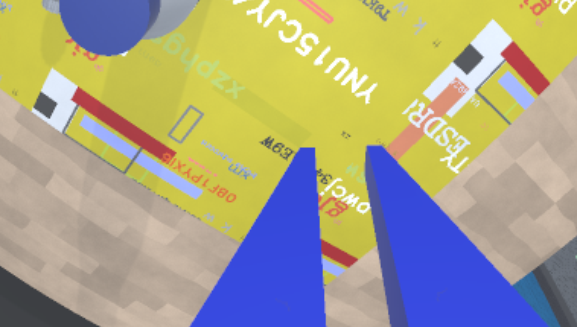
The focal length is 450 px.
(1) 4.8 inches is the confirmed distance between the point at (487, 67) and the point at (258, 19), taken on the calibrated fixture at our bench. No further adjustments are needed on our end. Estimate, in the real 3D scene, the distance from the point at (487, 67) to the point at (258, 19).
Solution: It's 4.8 inches.
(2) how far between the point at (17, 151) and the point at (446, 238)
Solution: 10.3 inches
